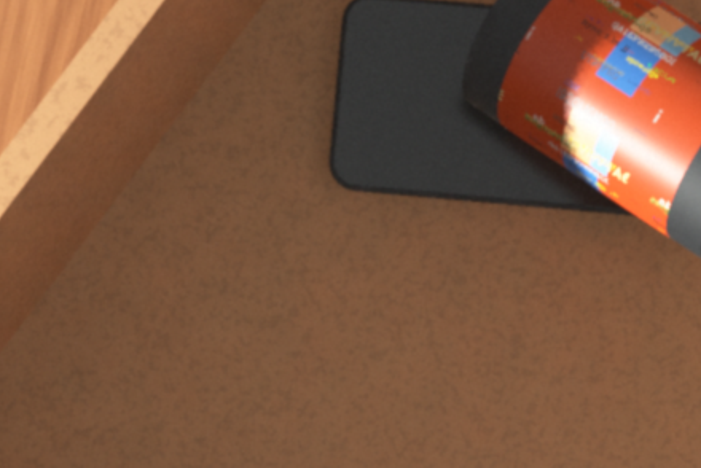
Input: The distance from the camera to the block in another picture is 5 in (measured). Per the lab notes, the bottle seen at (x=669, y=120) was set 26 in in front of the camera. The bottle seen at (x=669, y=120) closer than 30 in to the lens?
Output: Yes.
